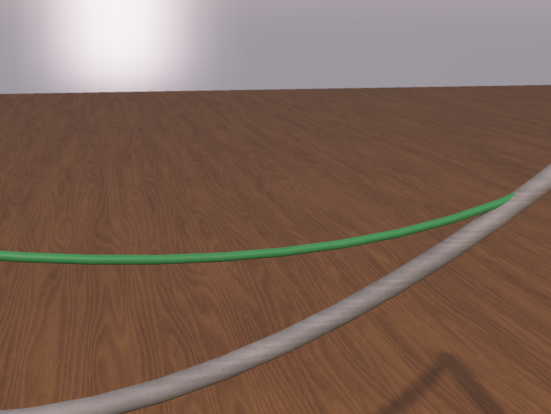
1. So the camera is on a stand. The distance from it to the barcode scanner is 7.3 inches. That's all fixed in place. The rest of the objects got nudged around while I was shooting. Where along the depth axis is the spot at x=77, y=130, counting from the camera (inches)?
About 113 inches
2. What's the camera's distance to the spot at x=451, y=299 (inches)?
About 45.3 inches
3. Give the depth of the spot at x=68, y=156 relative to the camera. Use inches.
About 91.8 inches
